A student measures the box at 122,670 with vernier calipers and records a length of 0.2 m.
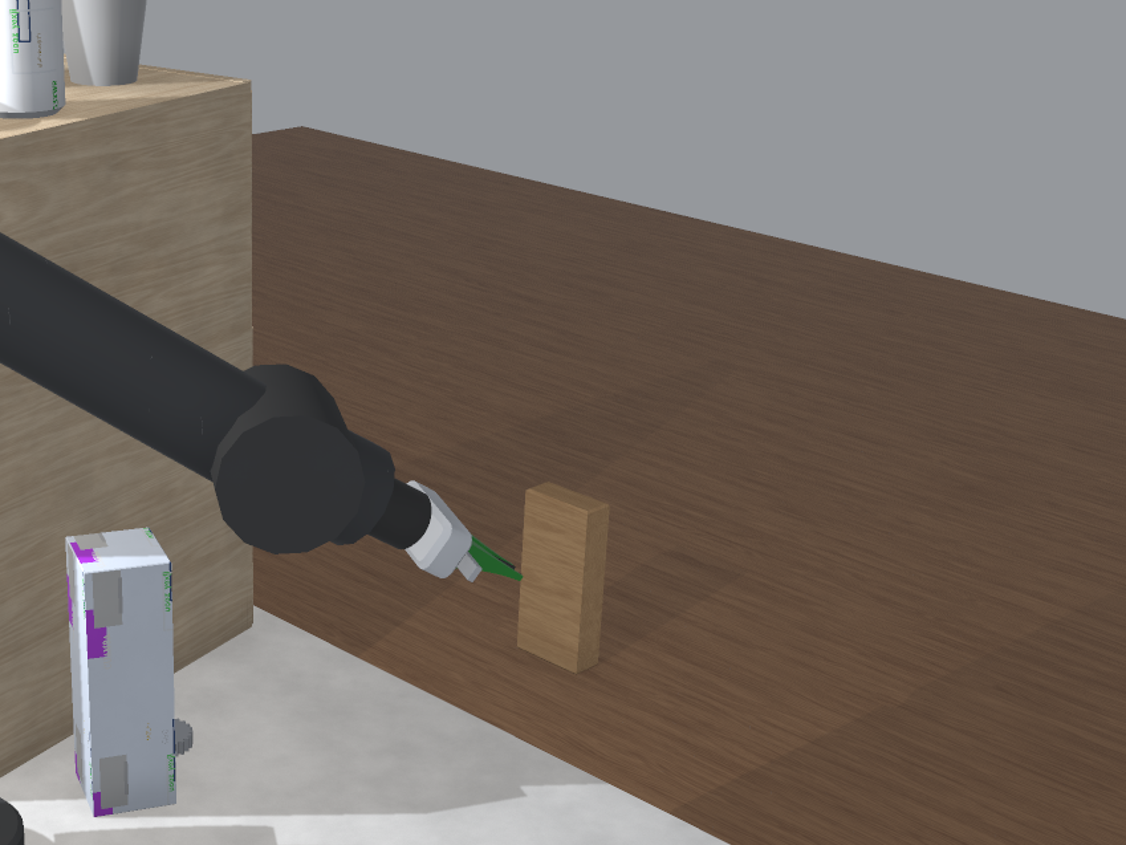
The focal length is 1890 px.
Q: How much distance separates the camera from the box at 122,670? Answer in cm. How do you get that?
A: True size ~ 20.0 cm (your figure)
Opposite edges: (117, 530), (129, 811)
Size in the image = sqrt((129 - 117)**2 + (811 - 530)**2) = 281 px
Distance from the camera = focal length * true size / size in the image = 1890 * 20.0 / 281 = 134.5 cm
